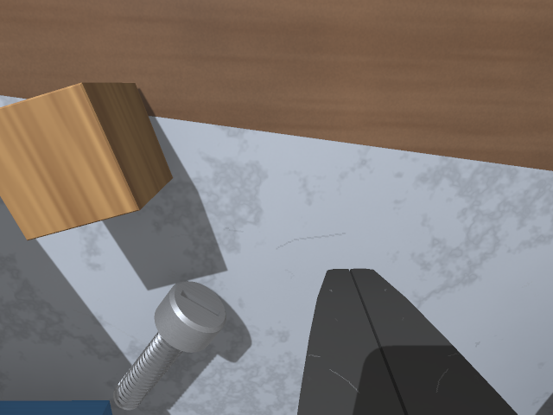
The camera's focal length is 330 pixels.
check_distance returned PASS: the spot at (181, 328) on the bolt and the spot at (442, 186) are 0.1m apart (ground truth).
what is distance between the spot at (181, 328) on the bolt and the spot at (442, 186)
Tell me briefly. Straight line: 0.1m.
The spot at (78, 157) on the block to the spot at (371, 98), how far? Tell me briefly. It comes to 0.084m.
